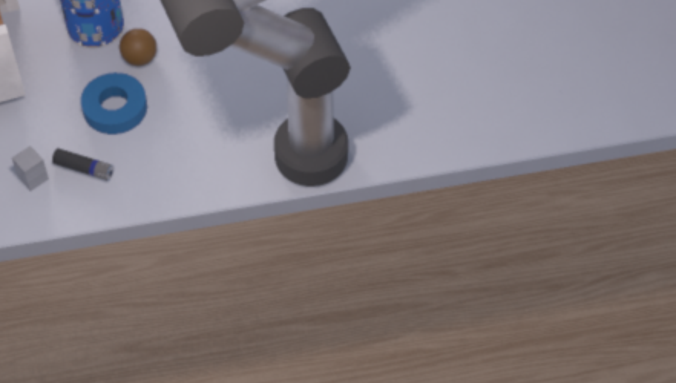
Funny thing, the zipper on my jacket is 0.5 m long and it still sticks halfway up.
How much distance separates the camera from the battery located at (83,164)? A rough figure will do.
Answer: ~1.5 m
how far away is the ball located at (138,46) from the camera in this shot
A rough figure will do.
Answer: ~1.6 m
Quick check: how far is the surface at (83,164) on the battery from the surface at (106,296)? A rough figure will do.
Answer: ~0.7 m
